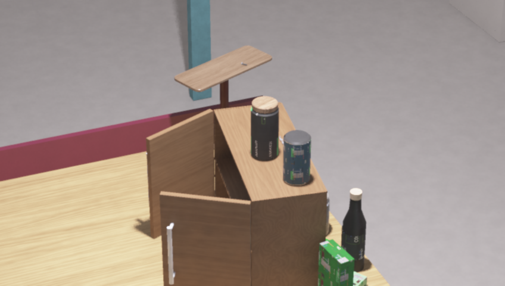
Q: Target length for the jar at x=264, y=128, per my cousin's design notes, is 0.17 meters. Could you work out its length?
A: 0.16 meters
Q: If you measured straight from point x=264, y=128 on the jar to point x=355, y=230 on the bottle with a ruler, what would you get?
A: 0.36 meters
